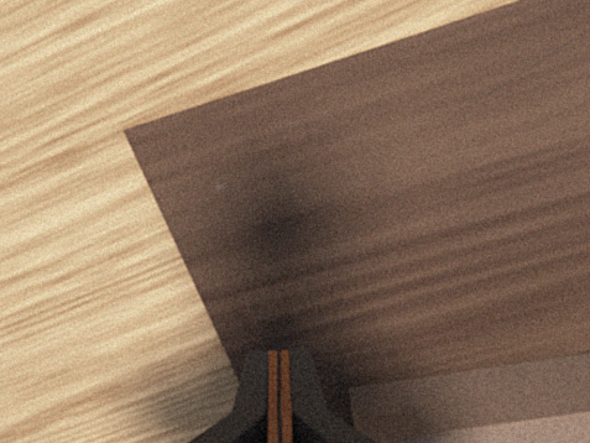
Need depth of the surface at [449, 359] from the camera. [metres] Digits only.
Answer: 0.146
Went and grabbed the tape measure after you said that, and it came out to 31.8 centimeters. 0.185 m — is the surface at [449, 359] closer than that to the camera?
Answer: No
